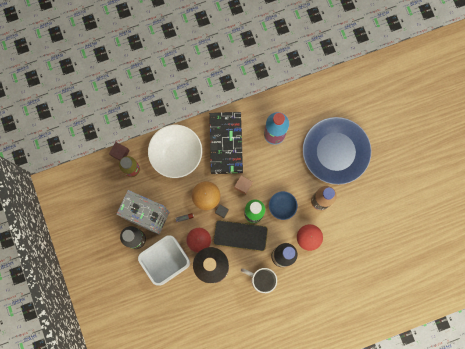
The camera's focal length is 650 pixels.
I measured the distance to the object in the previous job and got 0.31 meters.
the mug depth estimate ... 1.82 meters
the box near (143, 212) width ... 0.07 meters
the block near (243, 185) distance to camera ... 1.83 meters
